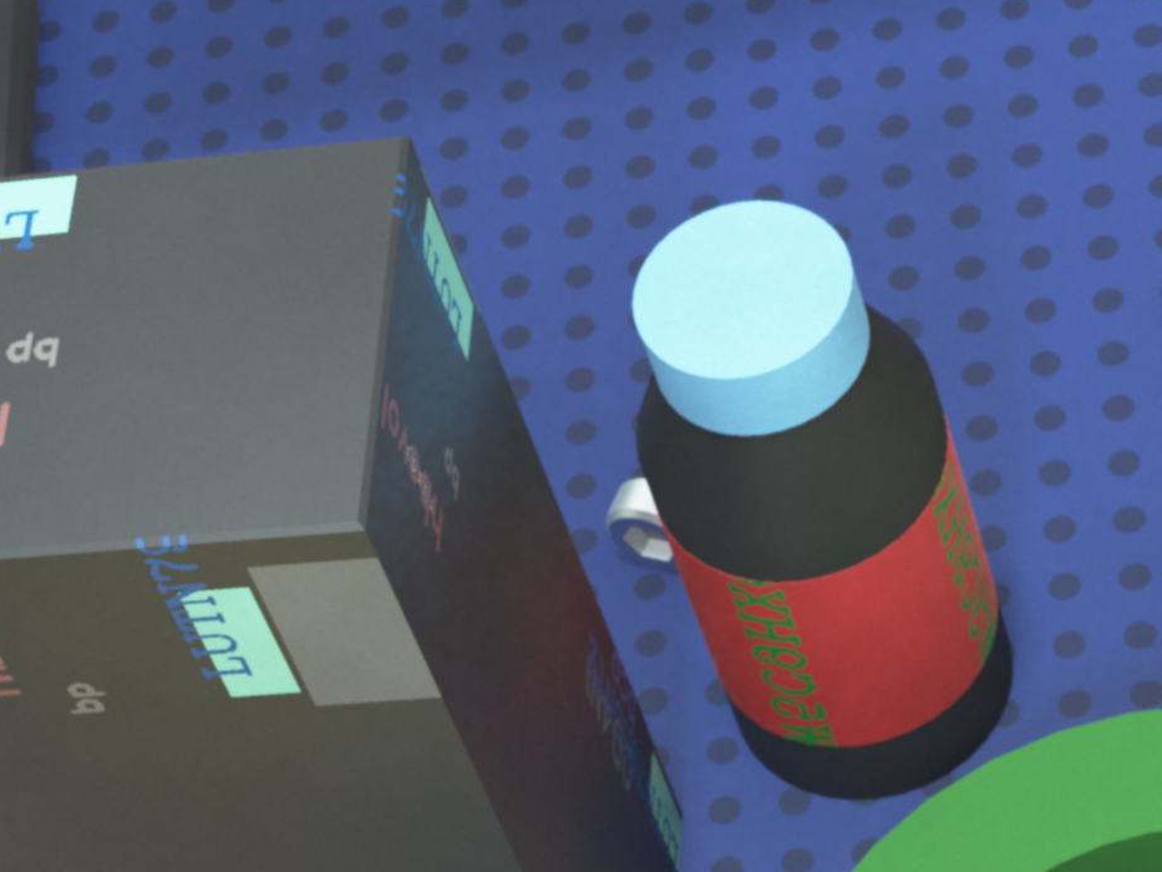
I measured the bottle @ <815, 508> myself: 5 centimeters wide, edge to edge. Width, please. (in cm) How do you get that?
True size ≈ 5.0 cm (as stated)
Answer: 5.0 cm
